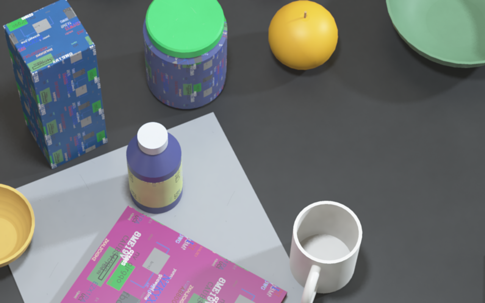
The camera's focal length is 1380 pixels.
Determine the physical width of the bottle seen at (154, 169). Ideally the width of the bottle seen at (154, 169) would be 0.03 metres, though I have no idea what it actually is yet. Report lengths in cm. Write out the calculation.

Depth ~ 140.5 cm
Endpoints: (127, 169), (181, 166)
Size in the image = sqrt((181 - 127)**2 + (169 - 166)**2) = 54 px
True size = depth * size in the image / focal length = 140.5 * 54 / 1380 = 5.5 cm
